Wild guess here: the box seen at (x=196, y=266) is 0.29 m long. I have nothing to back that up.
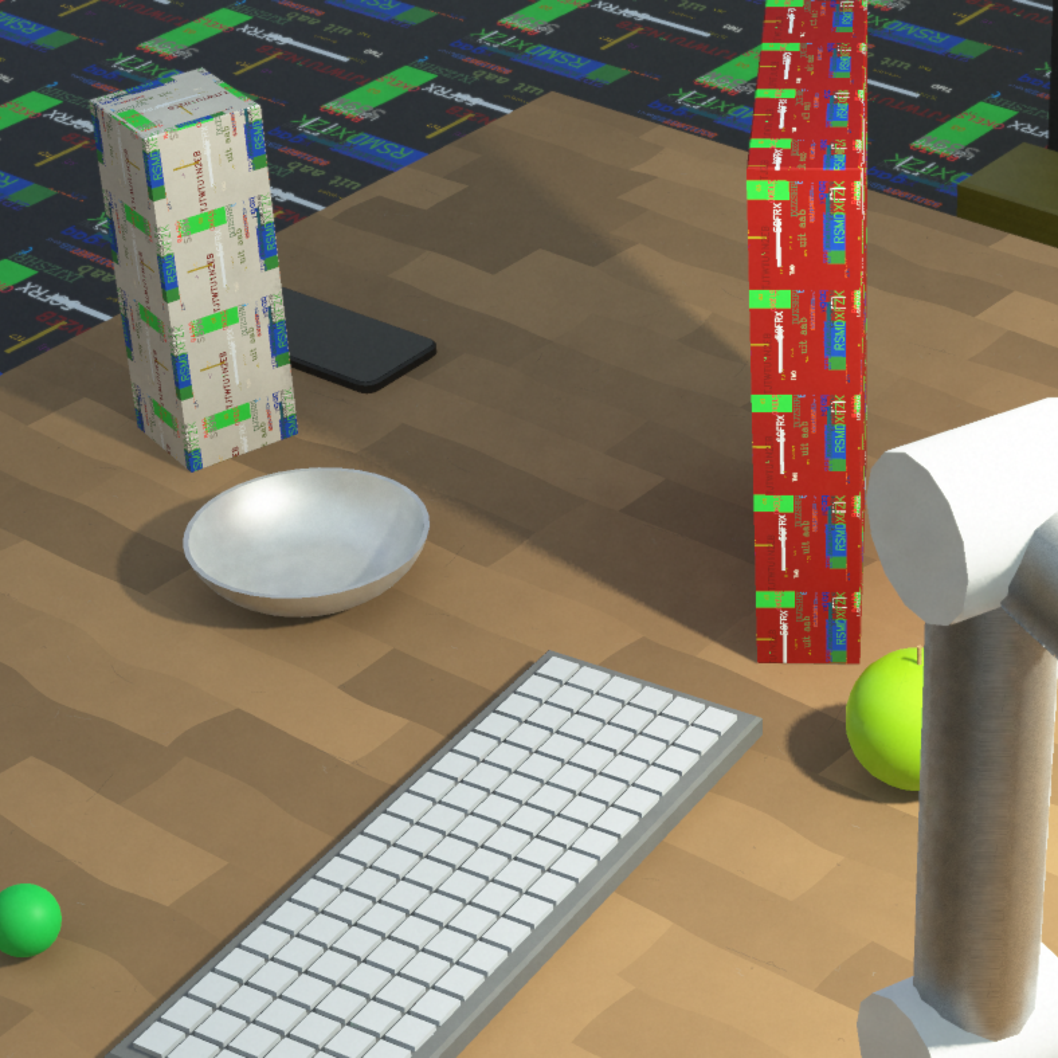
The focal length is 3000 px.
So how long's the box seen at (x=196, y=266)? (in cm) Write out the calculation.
Depth ≈ 174.0 cm
Endpoints: (170, 77), (227, 458)
Size in the image = √((227 - 170)² + (458 - 77)²) = 385 px
Actual size = depth × size in the image / focal length = 174.0 × 385 / 3000 = 22.3 cm
